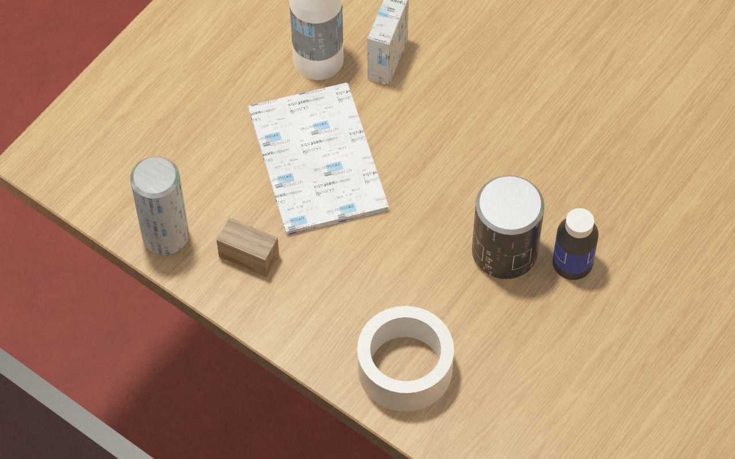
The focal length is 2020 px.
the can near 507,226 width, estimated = 7 cm
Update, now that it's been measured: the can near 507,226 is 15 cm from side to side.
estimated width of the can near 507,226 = 15 cm
